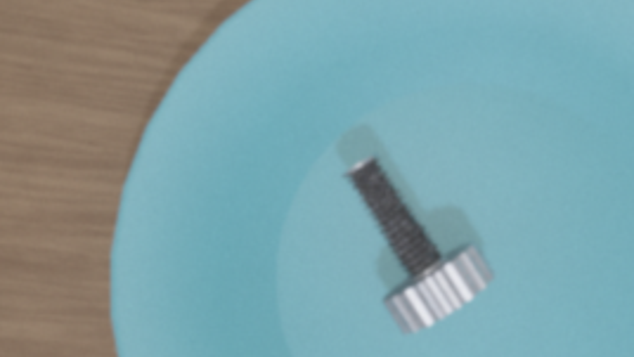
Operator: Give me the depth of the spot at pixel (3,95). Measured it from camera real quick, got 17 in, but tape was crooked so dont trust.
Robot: 15.1 in
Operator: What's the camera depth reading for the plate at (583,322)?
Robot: 14.5 in
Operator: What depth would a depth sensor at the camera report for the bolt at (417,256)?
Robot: 13.6 in
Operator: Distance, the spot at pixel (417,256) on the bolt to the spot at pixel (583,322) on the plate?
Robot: 2.8 in
